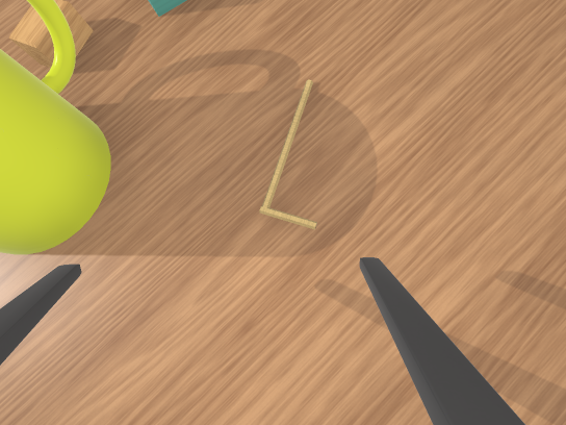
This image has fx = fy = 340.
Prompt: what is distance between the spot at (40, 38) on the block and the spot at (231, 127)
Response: 12.1cm

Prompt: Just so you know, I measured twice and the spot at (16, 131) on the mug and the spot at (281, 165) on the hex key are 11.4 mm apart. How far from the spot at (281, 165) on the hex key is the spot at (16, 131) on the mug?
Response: It looks closer to 11.4cm, so I'd double-check that 11.4 mm.

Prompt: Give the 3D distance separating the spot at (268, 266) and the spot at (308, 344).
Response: 4cm

